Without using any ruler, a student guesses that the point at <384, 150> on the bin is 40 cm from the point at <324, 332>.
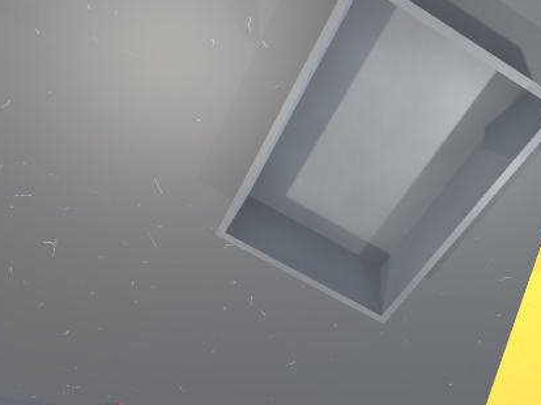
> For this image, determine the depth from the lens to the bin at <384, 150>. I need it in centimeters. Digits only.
35.4
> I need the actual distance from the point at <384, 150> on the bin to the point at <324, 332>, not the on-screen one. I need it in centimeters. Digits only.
20.3
